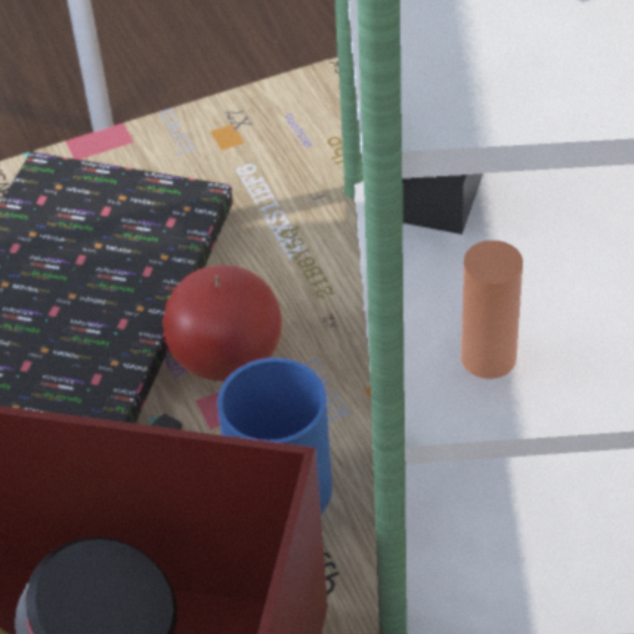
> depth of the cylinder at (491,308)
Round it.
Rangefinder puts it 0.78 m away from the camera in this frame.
0.78 m, as you mentioned.
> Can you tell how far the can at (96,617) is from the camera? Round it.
That's 0.85 m.
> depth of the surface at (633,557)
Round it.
Depth: 0.98 m.
